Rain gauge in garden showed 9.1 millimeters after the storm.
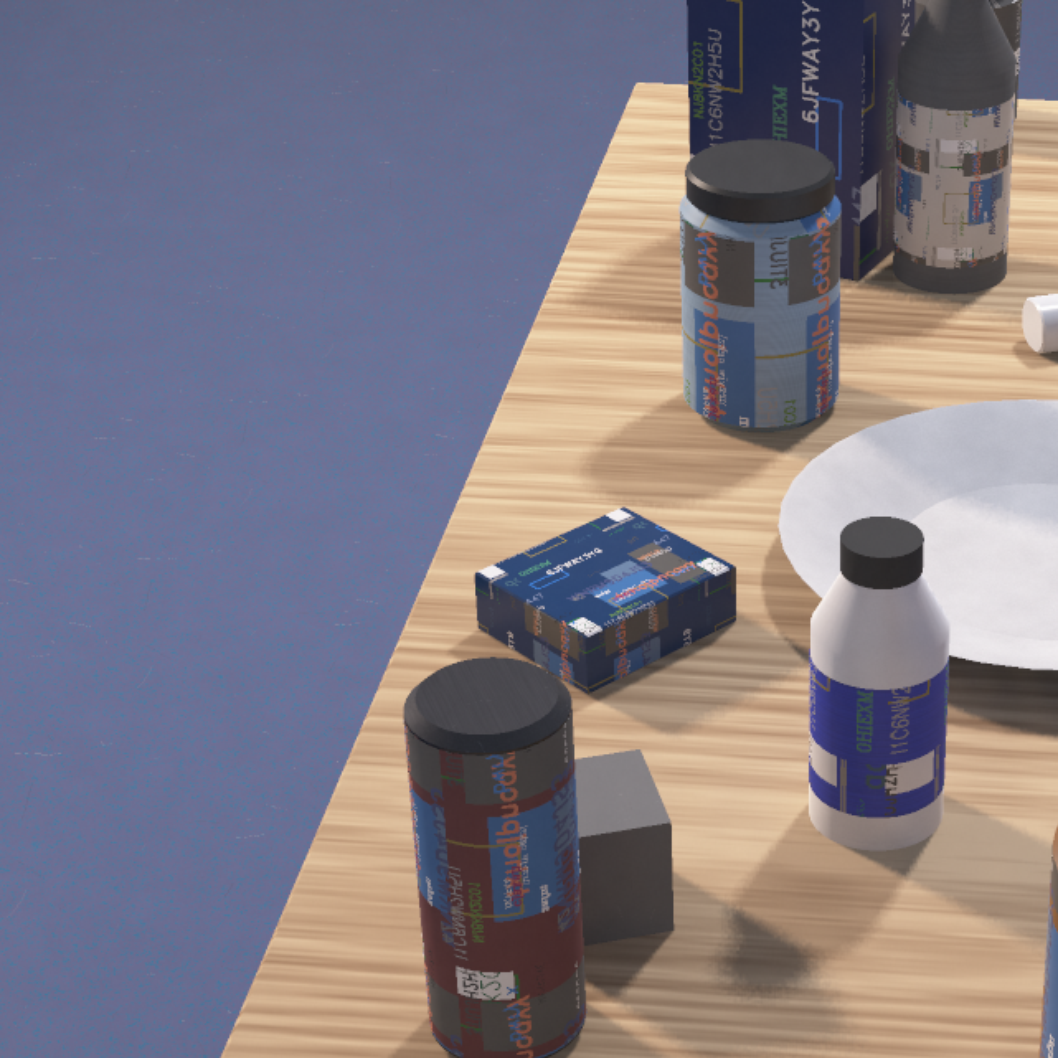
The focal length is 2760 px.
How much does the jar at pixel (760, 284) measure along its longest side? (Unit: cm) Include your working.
Distance from the camera ≈ 129.9 cm
Edges: (760, 139), (760, 431)
Size in the image = 431 − 139 = 292 px
Actual size = distance from the camera × size in the image ÷ focal length = 129.9 × 292 ÷ 2760 = 13.7 cm
